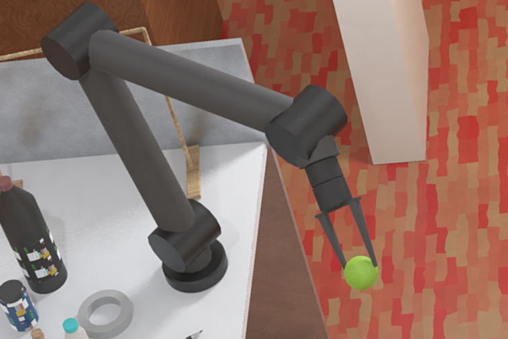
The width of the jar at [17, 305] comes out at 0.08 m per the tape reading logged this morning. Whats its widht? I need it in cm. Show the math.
True size = 8.0 cm (from the question)
So the width is 8.0 cm.
